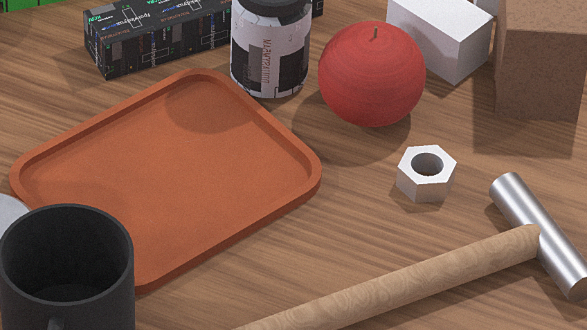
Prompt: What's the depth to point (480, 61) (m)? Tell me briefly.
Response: Roughly 1.74 m.

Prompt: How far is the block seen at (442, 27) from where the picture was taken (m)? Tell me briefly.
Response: Depth: 1.71 m.

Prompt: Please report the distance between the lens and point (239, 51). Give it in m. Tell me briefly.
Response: 1.68 m, roughly.

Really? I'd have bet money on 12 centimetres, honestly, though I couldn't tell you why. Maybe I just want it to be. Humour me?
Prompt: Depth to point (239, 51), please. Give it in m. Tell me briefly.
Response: It's 1.68 m away.

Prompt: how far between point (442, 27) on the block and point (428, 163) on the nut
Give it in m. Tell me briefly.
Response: 0.12 m or so.

